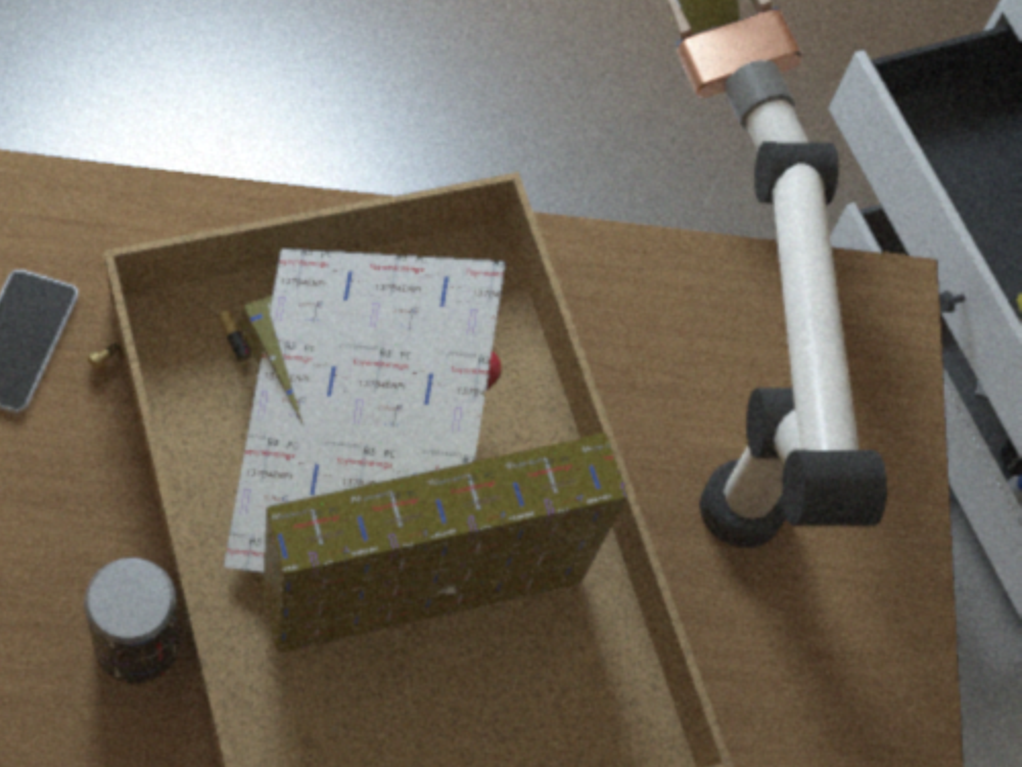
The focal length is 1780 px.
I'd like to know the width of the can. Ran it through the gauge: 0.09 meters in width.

0.09 meters

